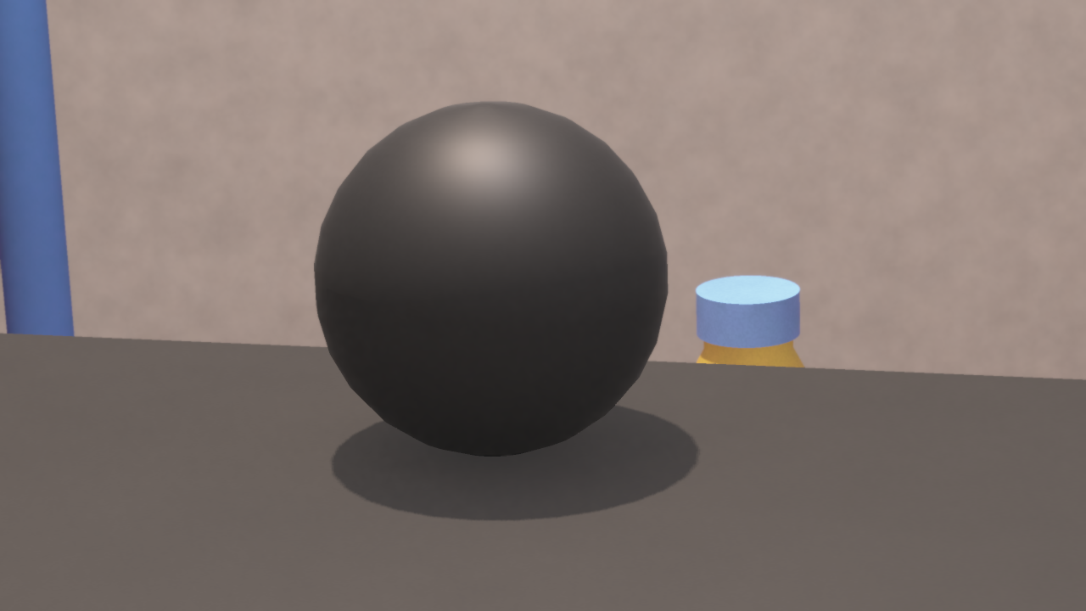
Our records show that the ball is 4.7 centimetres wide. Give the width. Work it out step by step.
Physical size ≈ 4.7 cm (your figure)
So the width is 4.7 cm.
